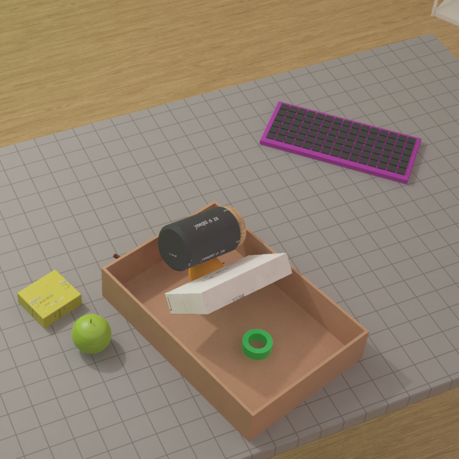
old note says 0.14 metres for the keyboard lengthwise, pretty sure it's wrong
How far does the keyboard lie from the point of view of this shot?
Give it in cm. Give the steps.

Physical span ≈ 29.8 cm
Opposite edges: (268, 121), (413, 161)
Apparent span = √((413 − 268)² + (161 − 121)²) = 150 px
Focal length ≈ 1080 px
Depth = focal length × physical span / apparent span = 1080 × 29.8 / 150 = 214.6 cm
